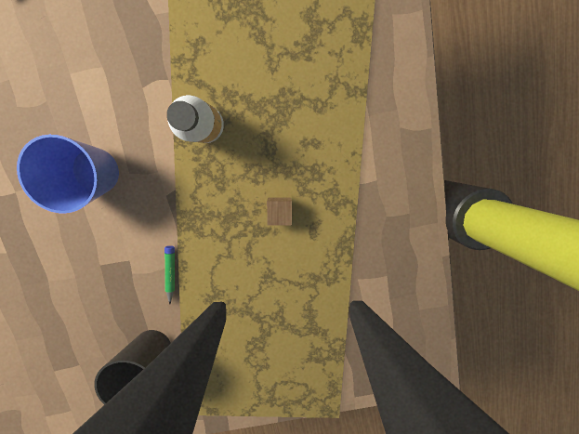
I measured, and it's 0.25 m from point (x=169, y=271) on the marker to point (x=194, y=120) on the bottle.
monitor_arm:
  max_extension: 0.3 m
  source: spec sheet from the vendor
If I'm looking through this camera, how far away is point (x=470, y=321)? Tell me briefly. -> The depth is 1.267 m.
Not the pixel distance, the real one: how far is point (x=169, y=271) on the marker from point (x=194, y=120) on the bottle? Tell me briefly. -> It's 0.25 m, as stated.
